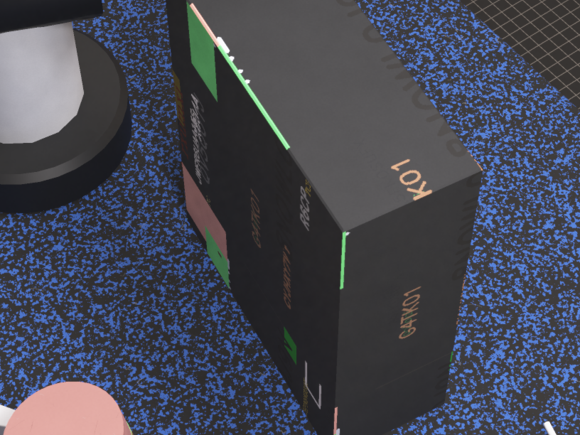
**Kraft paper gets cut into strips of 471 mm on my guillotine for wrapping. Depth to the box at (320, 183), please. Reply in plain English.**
The depth at the box at (320, 183) is 628 mm.

